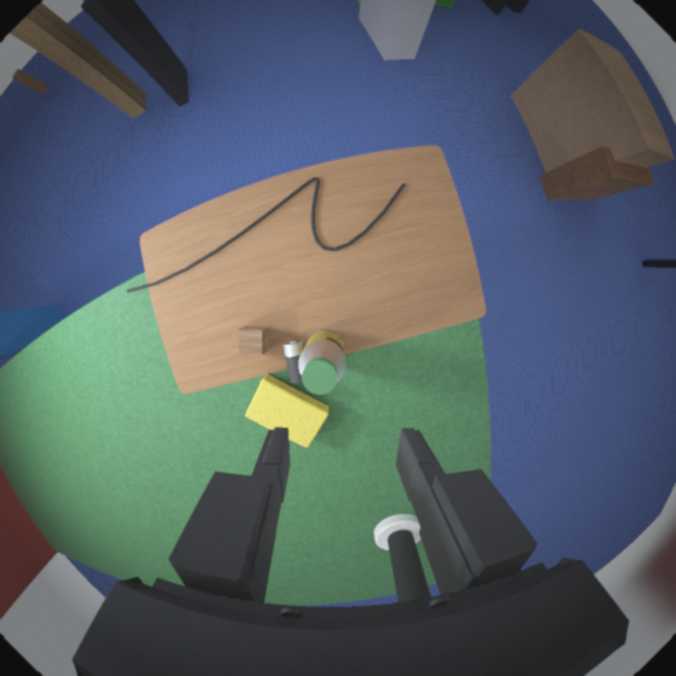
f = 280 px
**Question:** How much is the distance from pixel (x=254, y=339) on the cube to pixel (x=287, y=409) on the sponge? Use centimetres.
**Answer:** 9.9 centimetres or so.

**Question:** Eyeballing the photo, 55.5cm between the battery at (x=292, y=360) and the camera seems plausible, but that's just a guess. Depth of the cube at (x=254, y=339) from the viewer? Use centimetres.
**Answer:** Somewhere near 32.9 centimetres.

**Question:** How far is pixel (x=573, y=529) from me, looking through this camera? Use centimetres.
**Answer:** About 138.1 centimetres from the camera.

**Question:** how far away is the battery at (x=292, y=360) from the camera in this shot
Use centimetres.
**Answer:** Depth: 33.9 centimetres.

